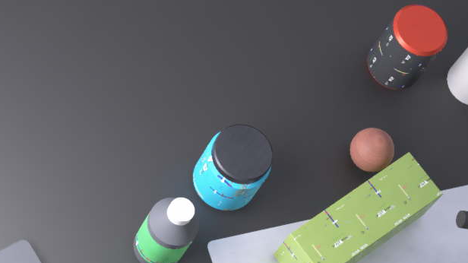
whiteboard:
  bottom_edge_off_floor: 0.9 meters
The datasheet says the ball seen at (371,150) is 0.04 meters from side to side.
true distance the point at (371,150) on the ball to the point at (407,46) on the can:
0.1 meters.
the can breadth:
0.05 meters.
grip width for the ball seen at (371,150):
0.04 meters.
